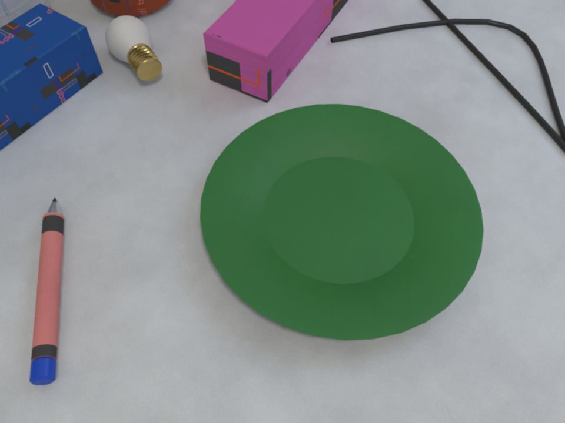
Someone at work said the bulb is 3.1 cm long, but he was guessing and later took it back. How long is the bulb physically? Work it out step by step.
Distance ~ 30.8 cm
Opposite edges: (110, 22), (162, 68)
Size in the image = sqrt((162 - 110)**2 + (68 - 22)**2) = 69 px
Focal length ~ 490 px
True size = distance * size in the image / focal length = 30.8 * 69 / 490 = 4.3 cm
